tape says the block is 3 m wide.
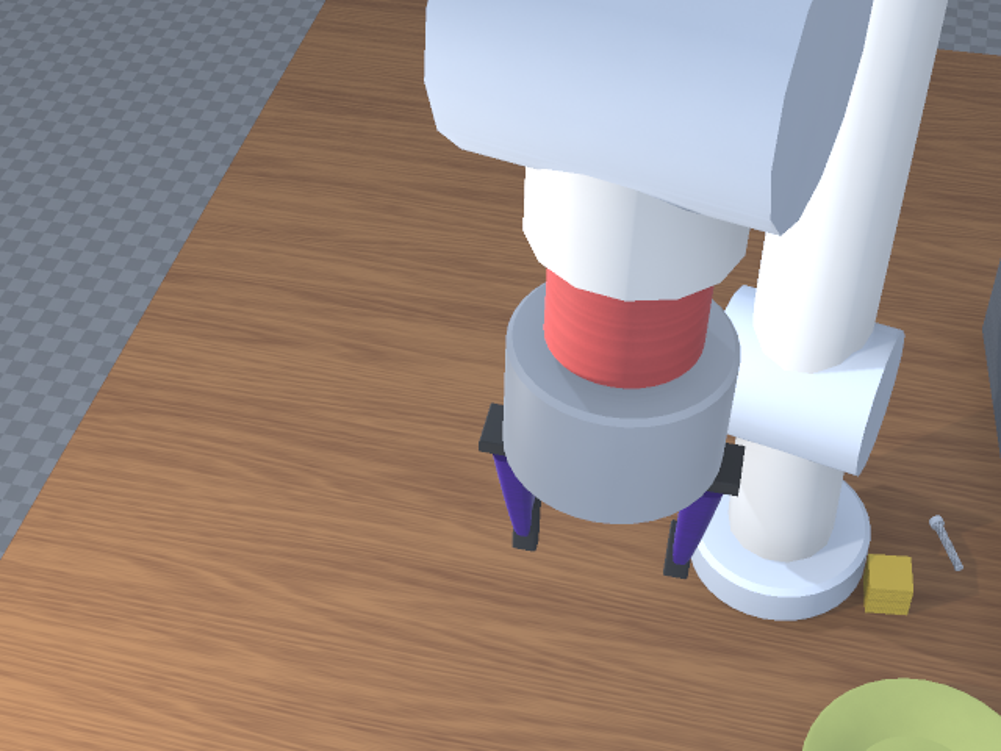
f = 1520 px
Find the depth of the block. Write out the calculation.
3 m can't be right, so I'll go by the picture.
True span ~ 3.1 cm
Endpoints: (864, 584), (912, 584)
Span in pixels = 912 - 864 = 48 px
Depth = focal length * true span / span in pixels = 1520 * 3.1 / 48 = 98.2 cm
